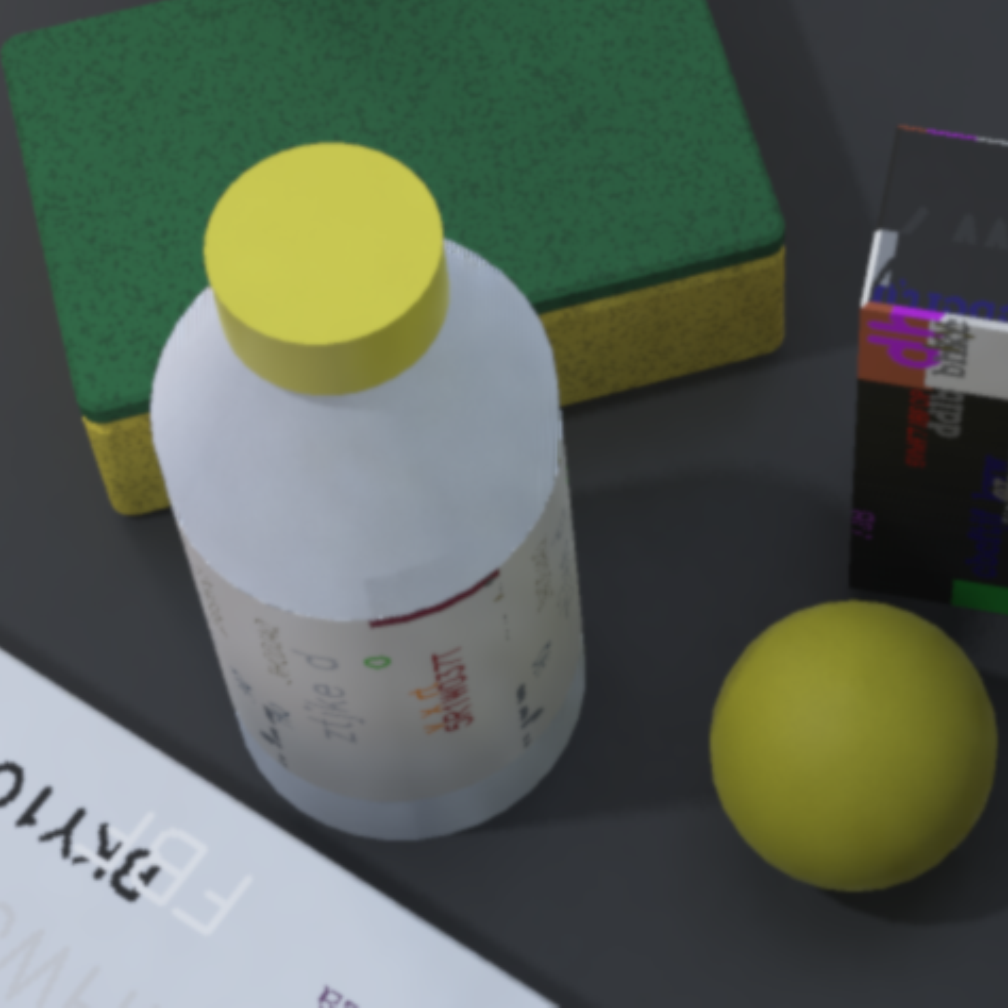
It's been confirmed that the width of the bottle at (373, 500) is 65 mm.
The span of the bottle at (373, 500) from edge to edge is 65 mm.
